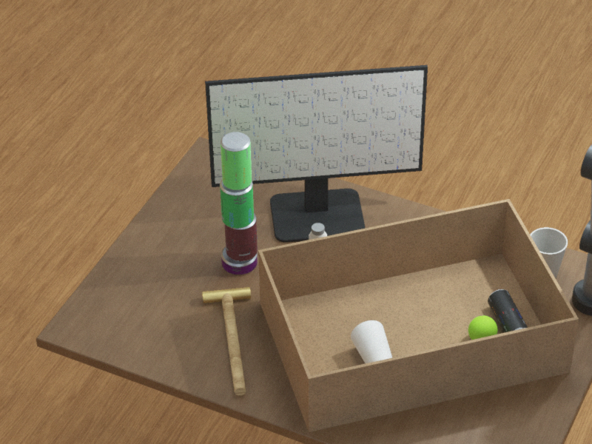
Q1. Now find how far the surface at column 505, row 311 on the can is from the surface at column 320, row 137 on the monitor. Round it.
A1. My estimate is 0.6 m.

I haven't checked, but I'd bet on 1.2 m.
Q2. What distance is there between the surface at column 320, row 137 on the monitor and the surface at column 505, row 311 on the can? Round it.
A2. Roughly 0.6 m in a straight line.

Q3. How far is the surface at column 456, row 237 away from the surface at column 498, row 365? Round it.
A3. Around 0.4 m.

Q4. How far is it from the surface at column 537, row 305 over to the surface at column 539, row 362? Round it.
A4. It comes to 0.2 m.

